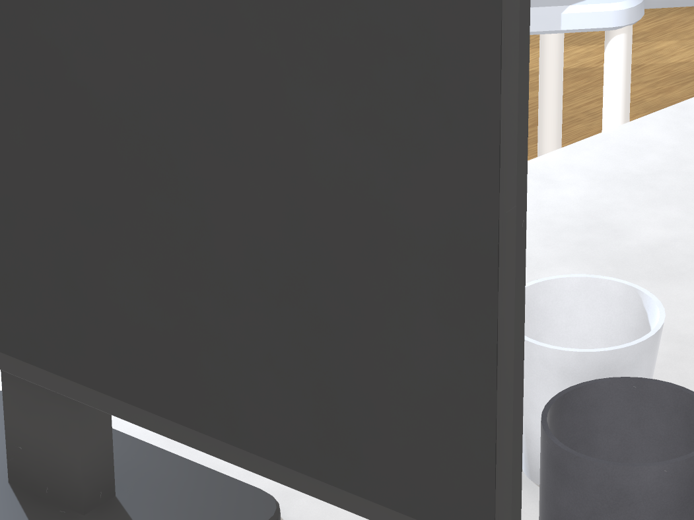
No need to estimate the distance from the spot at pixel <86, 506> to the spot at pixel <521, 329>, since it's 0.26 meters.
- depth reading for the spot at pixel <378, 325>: 1.1 meters.
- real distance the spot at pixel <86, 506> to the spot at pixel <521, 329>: 0.26 meters.
